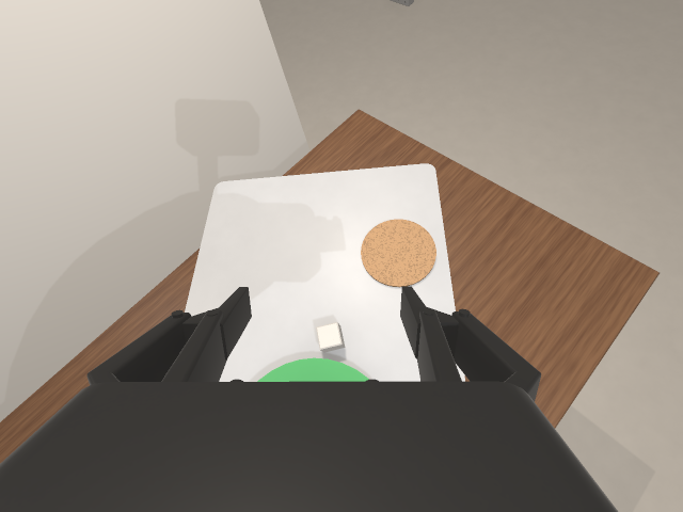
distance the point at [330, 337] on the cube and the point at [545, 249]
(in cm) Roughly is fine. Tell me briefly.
Looks like 31 cm.
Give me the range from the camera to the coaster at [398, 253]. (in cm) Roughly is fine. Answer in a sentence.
It's about 42 cm away.
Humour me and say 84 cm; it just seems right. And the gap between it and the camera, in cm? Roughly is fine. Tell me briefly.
Roughly 42 cm.
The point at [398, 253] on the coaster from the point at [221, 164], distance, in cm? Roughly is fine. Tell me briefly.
Somewhere around 51 cm.
